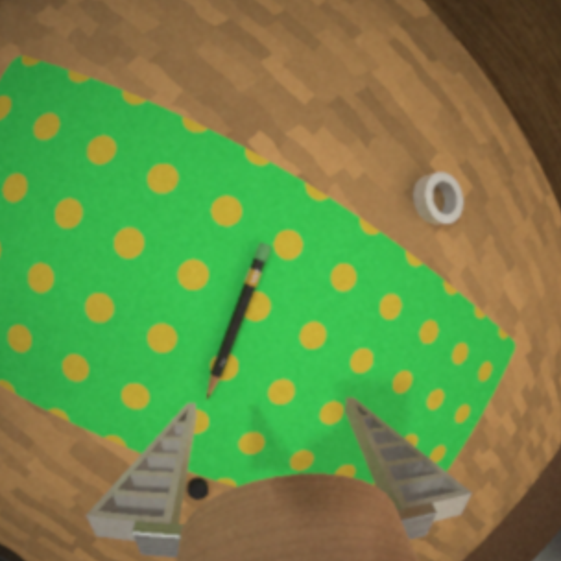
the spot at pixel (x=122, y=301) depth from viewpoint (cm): 25.7
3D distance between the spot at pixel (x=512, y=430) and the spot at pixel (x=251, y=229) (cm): 45.3
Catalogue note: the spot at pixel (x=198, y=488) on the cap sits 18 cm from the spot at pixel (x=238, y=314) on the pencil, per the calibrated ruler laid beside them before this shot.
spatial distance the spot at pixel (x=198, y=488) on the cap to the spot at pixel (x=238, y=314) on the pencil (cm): 18
